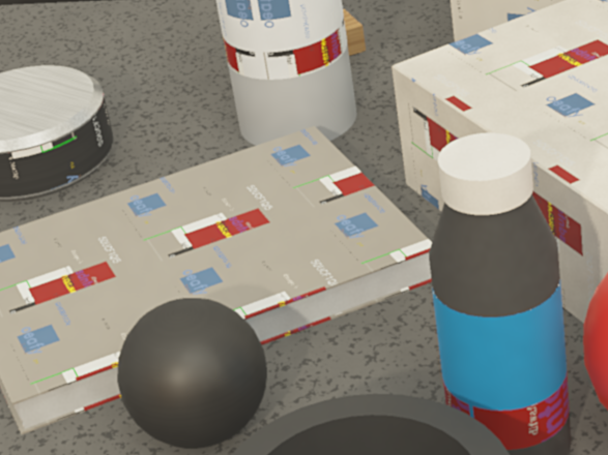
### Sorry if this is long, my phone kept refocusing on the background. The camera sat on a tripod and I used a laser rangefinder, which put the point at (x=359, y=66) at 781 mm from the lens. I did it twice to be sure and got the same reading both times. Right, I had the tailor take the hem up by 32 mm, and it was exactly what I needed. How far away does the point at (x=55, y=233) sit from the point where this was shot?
663 mm.

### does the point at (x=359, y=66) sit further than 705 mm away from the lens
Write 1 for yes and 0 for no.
1

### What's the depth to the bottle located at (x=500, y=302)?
485 mm.

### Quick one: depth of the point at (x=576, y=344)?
579 mm.

